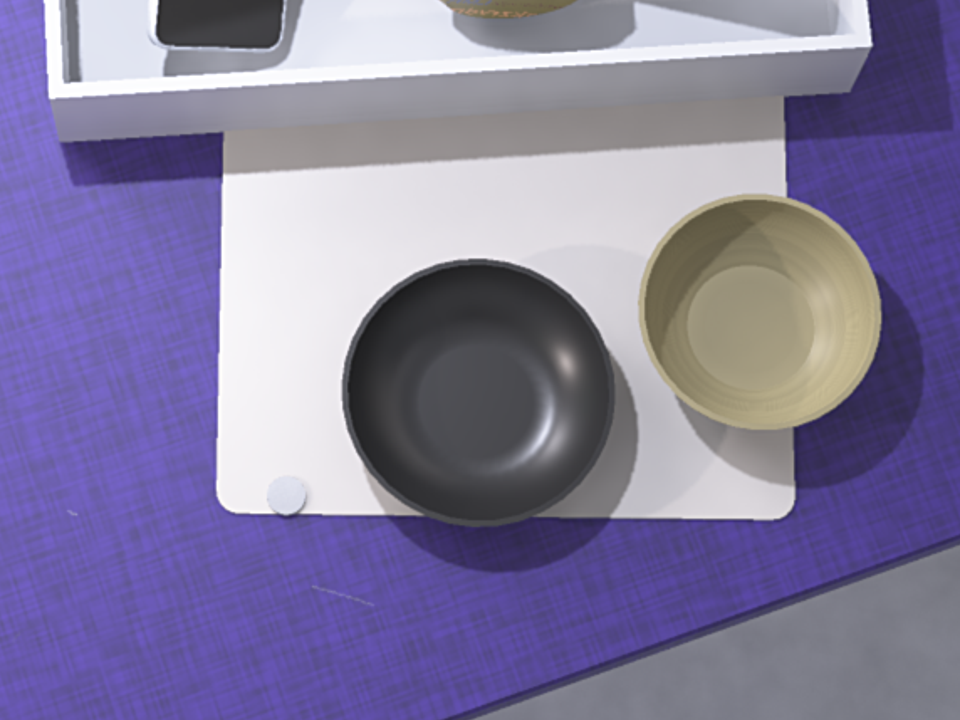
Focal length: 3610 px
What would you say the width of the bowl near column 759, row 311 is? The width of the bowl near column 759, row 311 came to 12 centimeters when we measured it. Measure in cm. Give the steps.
True size = 12.0 cm (your figure)
Answer: 12.0 cm
